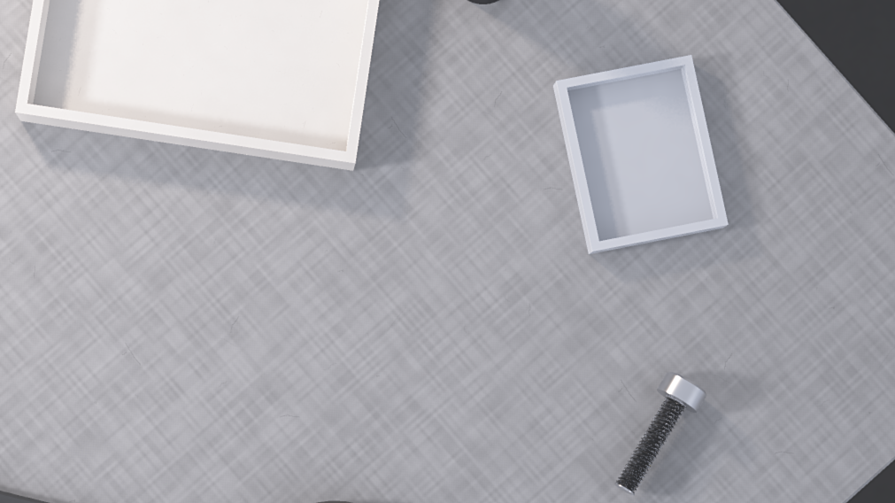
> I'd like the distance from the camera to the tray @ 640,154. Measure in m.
1.41 m.
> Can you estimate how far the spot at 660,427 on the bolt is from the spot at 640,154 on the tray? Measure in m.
0.19 m.
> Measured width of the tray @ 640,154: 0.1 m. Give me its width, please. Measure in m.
0.1 m.
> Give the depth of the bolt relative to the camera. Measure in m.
1.44 m.
